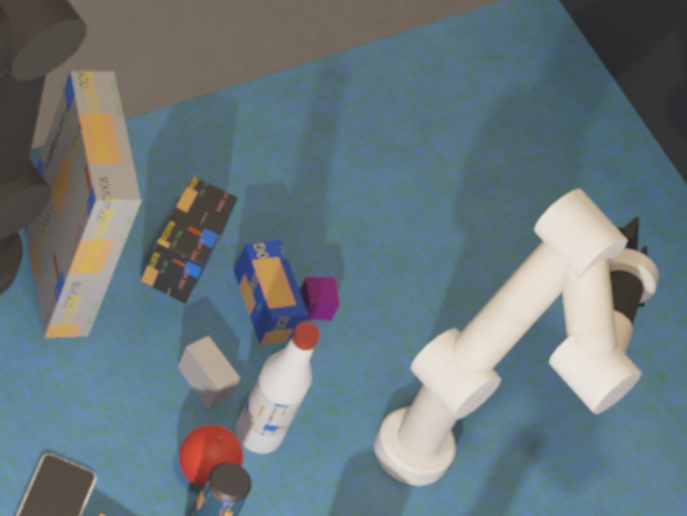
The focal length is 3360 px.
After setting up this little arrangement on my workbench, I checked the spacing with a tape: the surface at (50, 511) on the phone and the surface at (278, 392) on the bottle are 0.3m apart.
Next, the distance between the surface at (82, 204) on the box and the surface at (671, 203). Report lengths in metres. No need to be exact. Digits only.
0.9

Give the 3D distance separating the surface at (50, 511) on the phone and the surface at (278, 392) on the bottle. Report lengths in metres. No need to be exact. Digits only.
0.3

